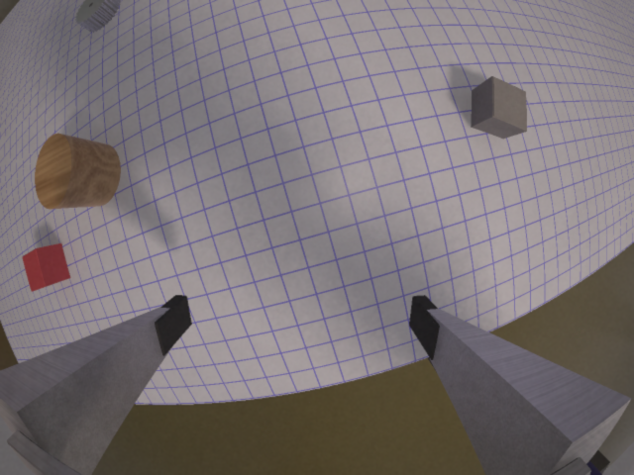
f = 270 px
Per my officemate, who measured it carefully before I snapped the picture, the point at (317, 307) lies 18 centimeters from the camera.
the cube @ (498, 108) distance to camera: 13.1 centimeters
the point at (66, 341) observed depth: 19.3 centimeters
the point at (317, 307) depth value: 18 centimeters
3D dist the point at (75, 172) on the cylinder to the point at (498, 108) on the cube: 27.1 centimeters
